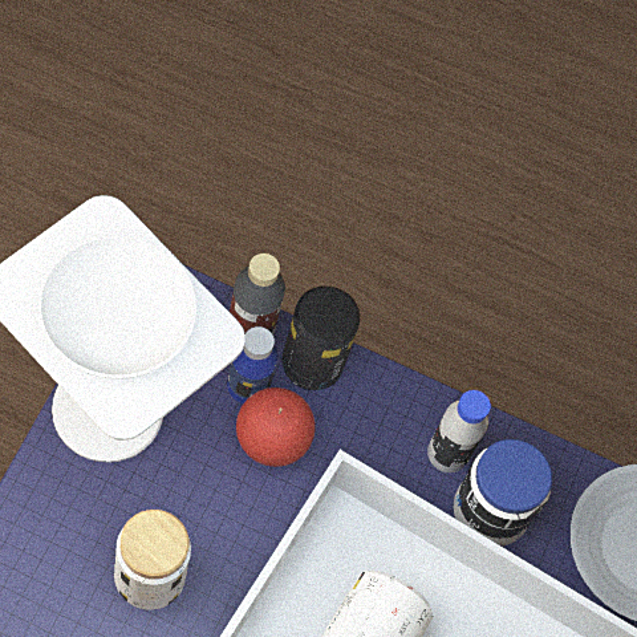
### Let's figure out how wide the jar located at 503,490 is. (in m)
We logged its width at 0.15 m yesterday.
0.15

